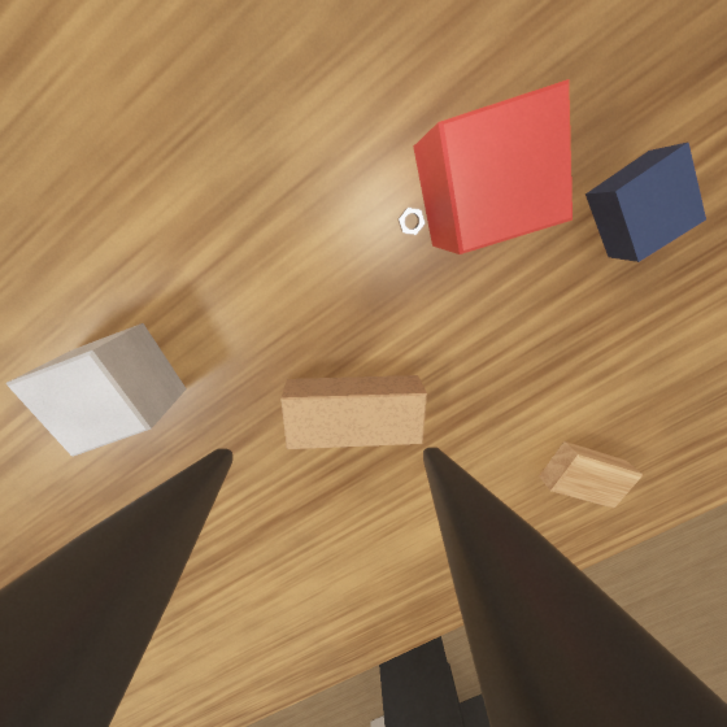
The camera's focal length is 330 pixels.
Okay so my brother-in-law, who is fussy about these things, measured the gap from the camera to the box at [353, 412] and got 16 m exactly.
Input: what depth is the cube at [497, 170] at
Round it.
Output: ~11 cm.
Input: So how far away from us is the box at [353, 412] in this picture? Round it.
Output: 16 m can't be right. It looks like about 16 cm.
